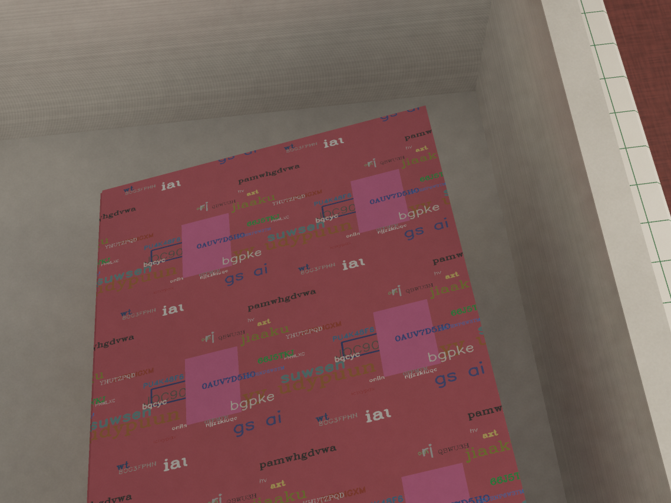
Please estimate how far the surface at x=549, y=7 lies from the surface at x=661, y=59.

Estimated: 135 cm.

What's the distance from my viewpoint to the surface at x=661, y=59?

Maybe 167 cm.

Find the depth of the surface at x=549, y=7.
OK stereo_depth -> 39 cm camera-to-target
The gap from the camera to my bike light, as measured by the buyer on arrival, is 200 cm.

Based on your figure, 39 cm.

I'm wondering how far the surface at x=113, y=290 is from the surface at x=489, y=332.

15 cm

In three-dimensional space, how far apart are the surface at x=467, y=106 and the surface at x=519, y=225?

It comes to 8 cm.

